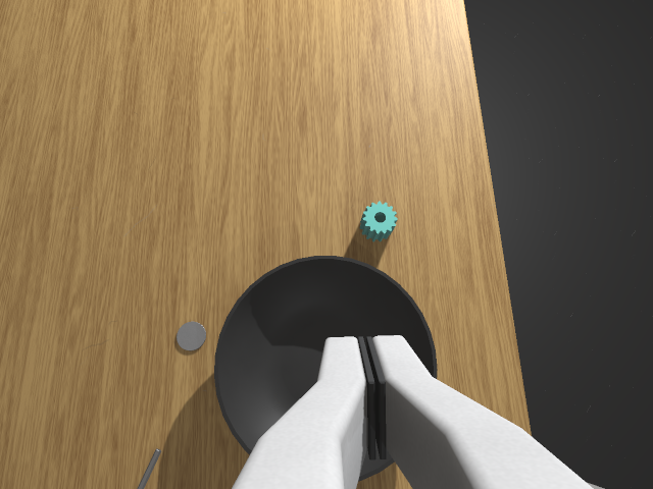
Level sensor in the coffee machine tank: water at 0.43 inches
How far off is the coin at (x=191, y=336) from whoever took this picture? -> Approx. 15 inches.
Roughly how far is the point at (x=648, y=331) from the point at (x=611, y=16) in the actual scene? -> Approx. 42 inches.
